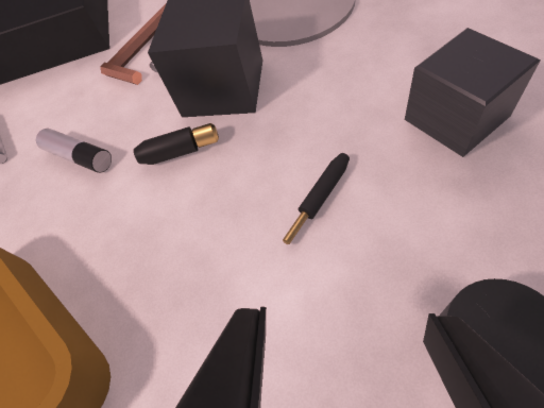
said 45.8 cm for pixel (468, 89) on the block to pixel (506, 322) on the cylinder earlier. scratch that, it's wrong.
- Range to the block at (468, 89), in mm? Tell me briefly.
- 159 millimeters from the camera.
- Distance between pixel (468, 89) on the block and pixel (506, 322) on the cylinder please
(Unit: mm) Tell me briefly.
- 96 millimeters
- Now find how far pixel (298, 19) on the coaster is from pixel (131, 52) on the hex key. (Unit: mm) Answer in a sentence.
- That's roughly 123 millimeters.
